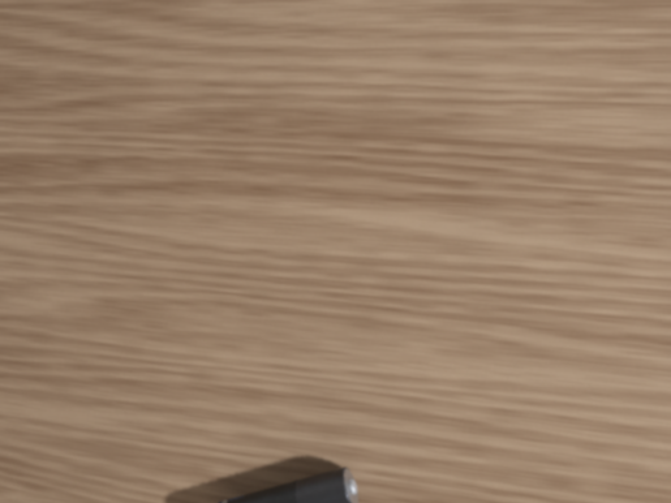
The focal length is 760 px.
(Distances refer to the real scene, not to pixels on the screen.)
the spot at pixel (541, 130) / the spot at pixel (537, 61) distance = 2.2 cm
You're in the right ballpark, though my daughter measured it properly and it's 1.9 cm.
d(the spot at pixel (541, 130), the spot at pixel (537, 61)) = 1.9 cm
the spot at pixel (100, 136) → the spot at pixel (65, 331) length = 6.6 cm
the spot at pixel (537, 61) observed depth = 21.1 cm
